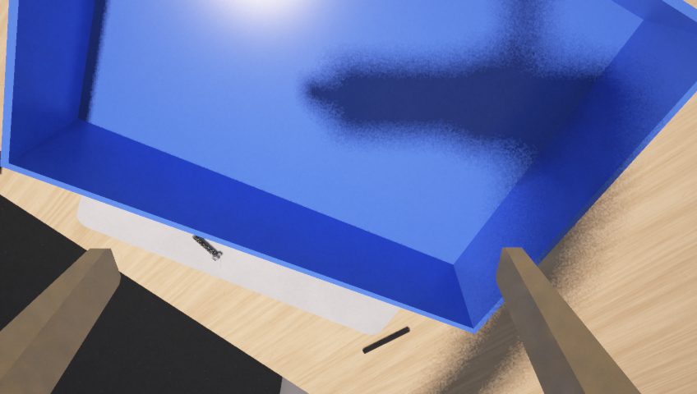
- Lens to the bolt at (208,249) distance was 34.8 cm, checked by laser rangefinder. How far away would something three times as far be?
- 104.4 cm.
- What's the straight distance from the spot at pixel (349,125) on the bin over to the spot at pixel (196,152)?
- 11.2 cm.
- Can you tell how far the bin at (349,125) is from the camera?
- 29.4 cm.
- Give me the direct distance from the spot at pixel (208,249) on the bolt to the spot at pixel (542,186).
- 25.8 cm.
